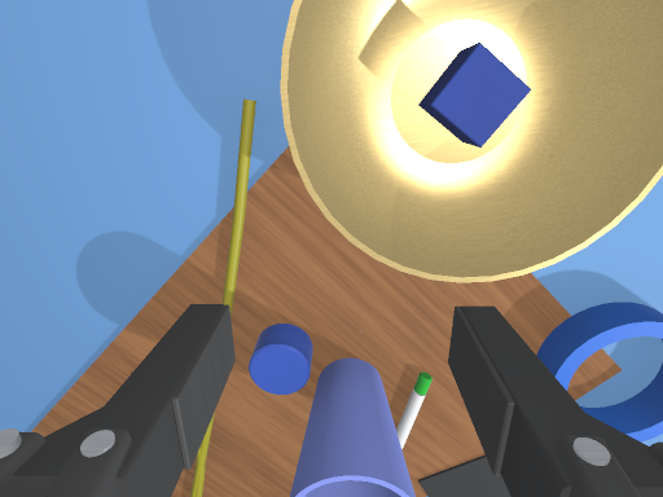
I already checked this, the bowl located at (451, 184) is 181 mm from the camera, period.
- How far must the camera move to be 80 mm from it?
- 101 mm
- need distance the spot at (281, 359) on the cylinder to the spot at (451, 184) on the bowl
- ~121 mm
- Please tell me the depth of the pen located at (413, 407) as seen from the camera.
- ~224 mm
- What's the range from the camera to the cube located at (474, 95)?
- ~144 mm
